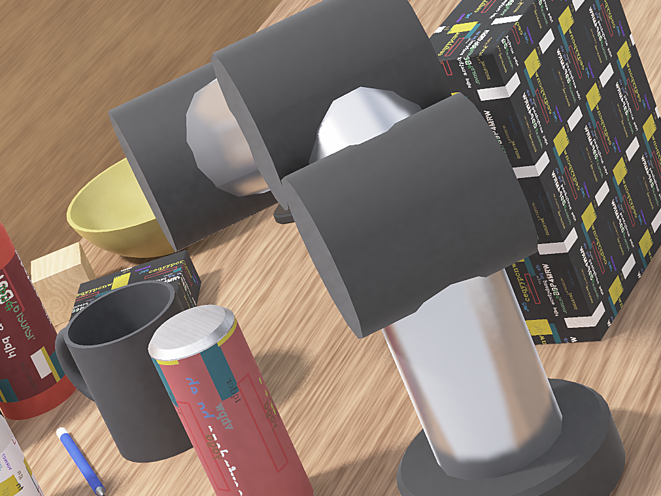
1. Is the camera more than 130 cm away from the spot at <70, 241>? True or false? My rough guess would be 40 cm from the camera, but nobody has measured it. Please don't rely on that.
true
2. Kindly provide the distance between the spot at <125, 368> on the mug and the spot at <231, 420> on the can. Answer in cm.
~16 cm
